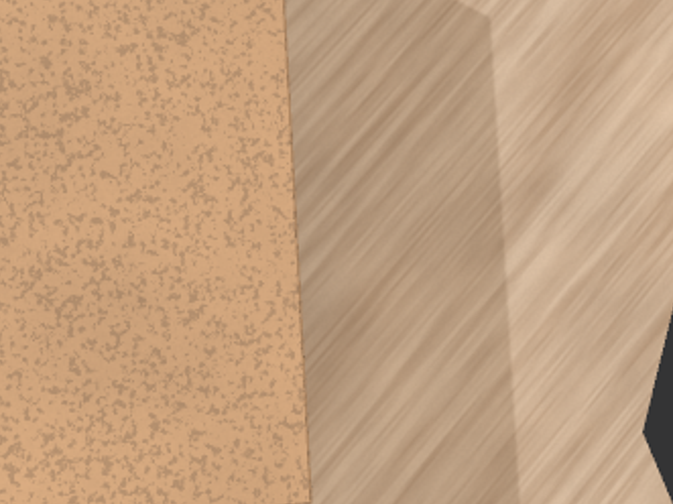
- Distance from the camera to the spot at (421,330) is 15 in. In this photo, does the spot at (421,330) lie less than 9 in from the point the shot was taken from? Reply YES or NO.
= NO
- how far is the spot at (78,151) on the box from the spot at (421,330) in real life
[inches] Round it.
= 6
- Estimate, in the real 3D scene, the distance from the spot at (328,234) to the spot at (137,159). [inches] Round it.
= 4
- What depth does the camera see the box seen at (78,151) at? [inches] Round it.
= 10
